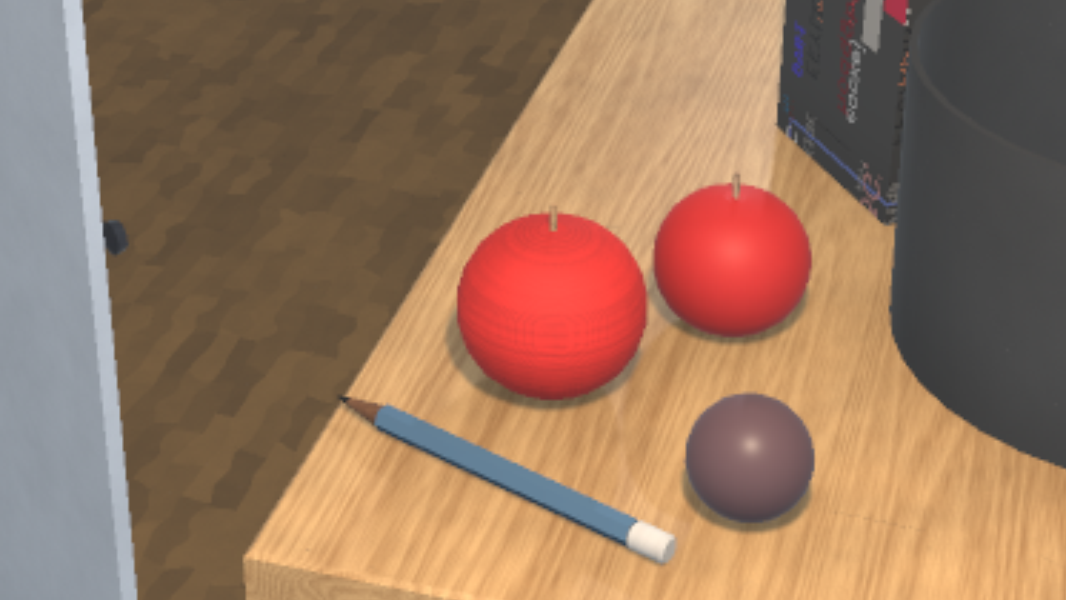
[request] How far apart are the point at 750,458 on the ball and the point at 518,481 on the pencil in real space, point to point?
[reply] Estimated: 3.2 inches.
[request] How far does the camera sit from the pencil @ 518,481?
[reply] Looks like 29 inches.
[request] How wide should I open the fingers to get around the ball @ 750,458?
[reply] About 1.6 inches across.
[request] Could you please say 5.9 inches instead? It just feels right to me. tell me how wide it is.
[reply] Somewhere near 1.6 inches.
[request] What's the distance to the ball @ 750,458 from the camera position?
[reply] That's 27.7 inches.
